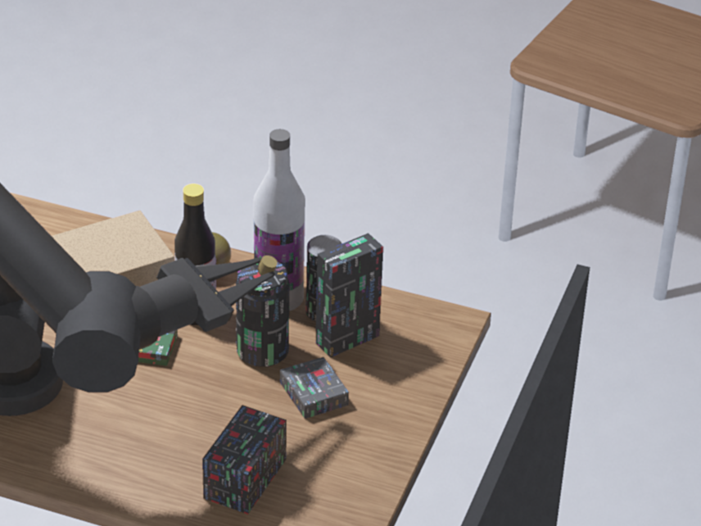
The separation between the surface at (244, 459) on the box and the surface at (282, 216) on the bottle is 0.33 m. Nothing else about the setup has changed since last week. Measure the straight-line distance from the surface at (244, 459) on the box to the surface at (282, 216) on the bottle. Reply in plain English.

Using the given value, 0.33 m.

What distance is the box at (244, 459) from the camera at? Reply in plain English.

The camera is 2.22 m from the box at (244, 459).

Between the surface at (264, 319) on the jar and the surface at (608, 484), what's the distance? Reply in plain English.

Straight line: 1.07 m.

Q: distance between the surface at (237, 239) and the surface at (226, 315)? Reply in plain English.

1.53 m

